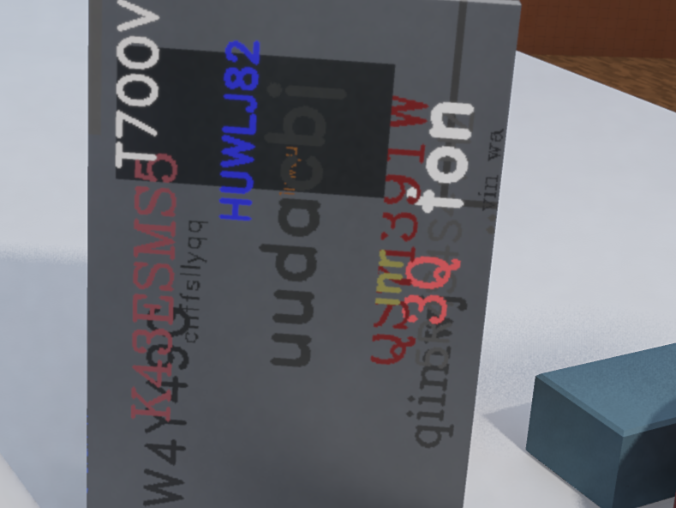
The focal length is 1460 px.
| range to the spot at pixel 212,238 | 35 centimeters |
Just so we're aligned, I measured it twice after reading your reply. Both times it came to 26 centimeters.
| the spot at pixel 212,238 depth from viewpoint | 26 centimeters |
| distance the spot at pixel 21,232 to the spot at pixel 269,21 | 23 centimeters |
